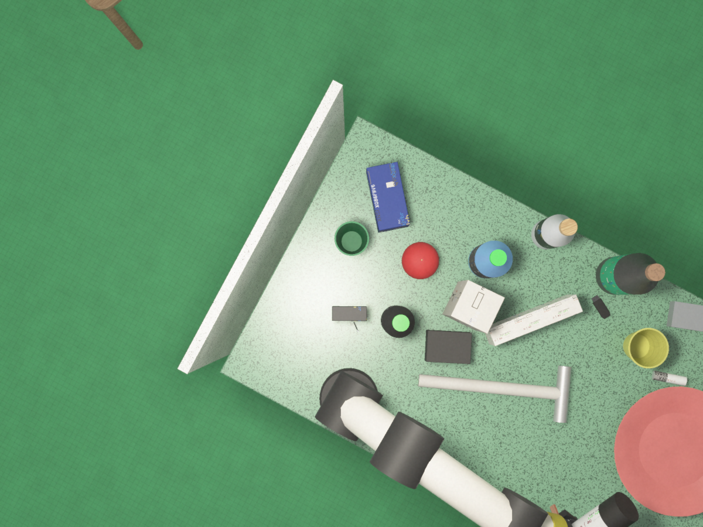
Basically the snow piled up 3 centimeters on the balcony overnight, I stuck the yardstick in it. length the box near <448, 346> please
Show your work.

Distance ≈ 214.1 cm
Edge pixels: (425, 345), (470, 348)
Span in pixels = √((470 - 425)² + (348 - 345)²) = 45 px
Focal length ≈ 1100 px
Actual span = distance × span in pixels / focal length = 214.1 × 45 / 1100 = 8.8 cm
